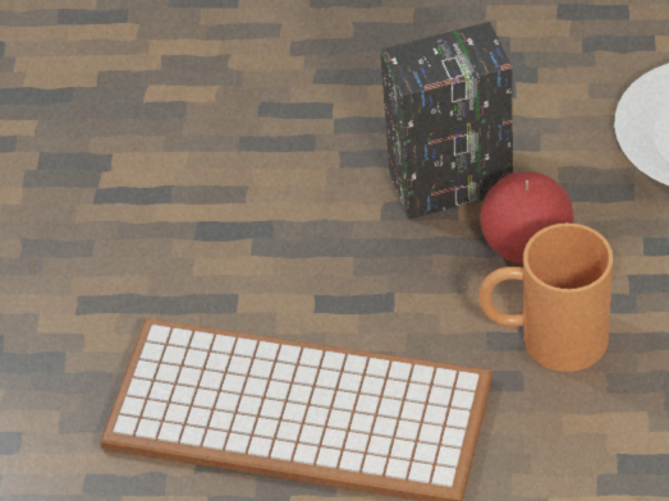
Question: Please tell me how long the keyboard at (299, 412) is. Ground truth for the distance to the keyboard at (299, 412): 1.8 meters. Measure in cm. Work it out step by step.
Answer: Distance from the camera ≈ 180.0 cm (from the question)
Edges: (123, 381), (476, 438)
Apparent span = sqrt((476 - 123)^2 + (438 - 381)^2) = 358 px
Focal length ≈ 2150 px
True span = distance from the camera * apparent span / focal length = 180.0 * 358 / 2150 = 30.0 cm
